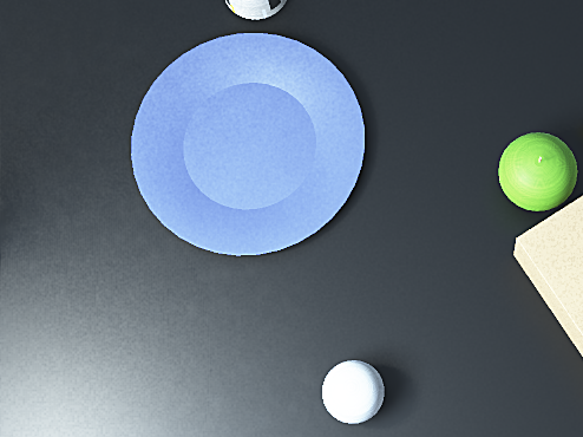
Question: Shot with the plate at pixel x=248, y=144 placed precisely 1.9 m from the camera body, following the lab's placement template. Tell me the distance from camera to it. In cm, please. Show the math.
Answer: Depth = 190.0 cm (from the question)
There's nothing to calculate: the depth is 190.0 cm.
